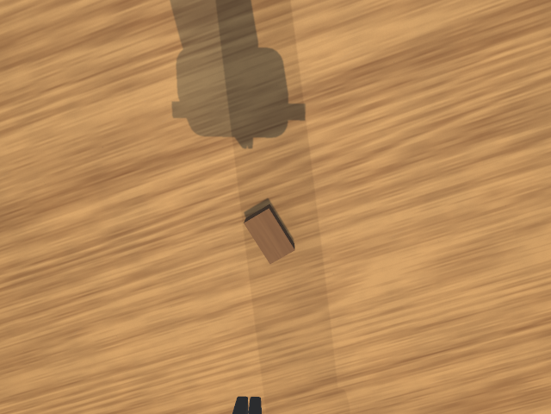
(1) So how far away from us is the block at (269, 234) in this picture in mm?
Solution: 342 mm
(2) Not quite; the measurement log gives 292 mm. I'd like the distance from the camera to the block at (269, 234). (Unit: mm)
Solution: 292 mm
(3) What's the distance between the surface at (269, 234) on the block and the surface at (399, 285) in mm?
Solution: 123 mm
